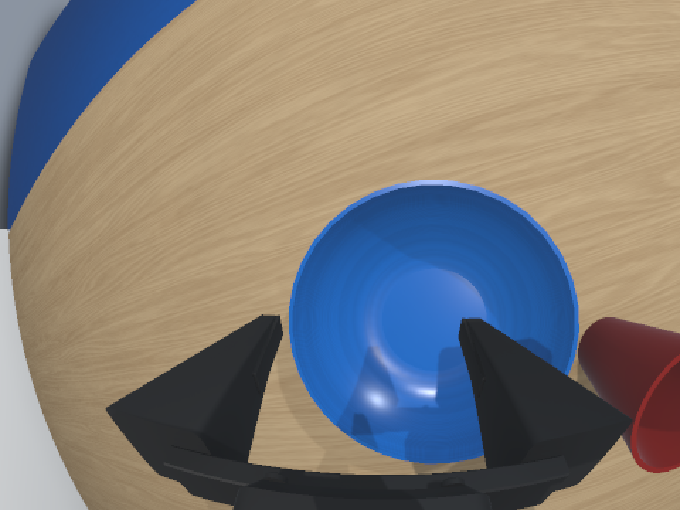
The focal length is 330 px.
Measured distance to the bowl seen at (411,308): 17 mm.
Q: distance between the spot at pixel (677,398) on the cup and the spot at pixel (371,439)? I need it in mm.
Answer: 202 mm
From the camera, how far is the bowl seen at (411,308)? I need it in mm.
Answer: That 17 mm doesn't fit this picture. I'd estimate 226 mm.
